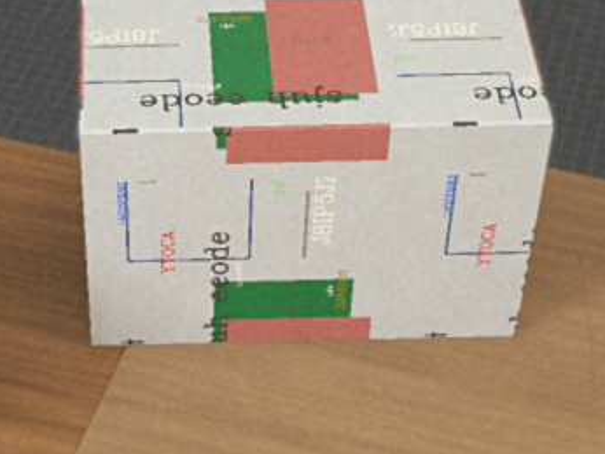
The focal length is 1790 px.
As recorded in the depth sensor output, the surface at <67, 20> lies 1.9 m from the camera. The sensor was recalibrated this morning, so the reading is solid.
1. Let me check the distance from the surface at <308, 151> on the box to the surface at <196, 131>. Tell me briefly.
0.027 m
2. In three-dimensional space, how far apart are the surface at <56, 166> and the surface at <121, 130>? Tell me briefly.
Straight line: 0.106 m.
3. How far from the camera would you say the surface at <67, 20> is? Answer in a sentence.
No need to estimate: it's 1.9 m.
